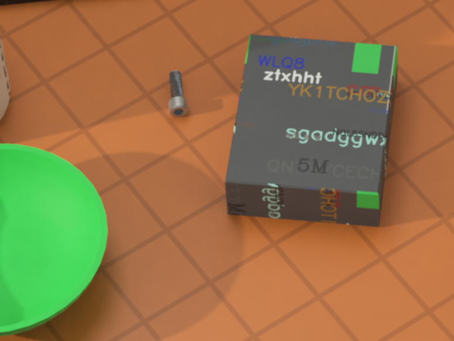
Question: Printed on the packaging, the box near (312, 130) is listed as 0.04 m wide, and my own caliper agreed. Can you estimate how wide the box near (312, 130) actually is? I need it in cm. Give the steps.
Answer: True span = 4.0 cm (your figure)
So the width is 4.0 cm.
